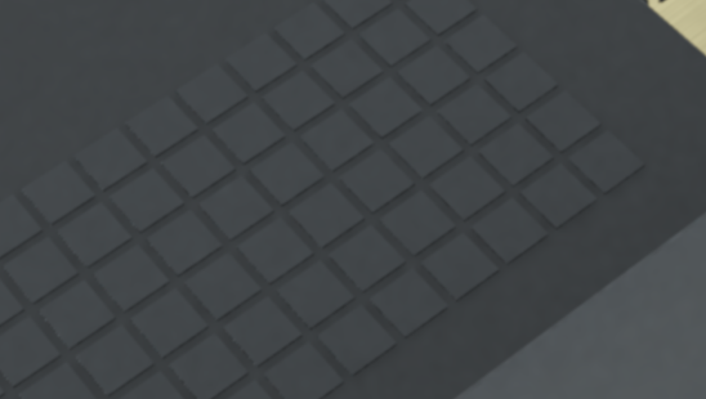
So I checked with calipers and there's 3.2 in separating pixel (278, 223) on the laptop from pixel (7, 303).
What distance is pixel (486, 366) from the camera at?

20.4 in

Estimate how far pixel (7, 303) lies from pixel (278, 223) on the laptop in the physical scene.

3.2 in

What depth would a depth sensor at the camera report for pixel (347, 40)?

22.9 in

